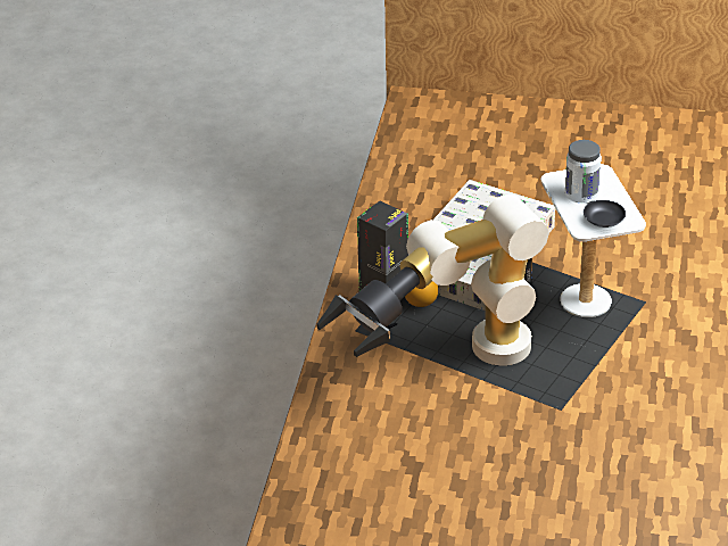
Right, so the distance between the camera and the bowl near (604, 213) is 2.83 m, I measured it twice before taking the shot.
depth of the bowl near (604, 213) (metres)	2.83
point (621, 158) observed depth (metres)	3.31
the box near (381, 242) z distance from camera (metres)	2.91
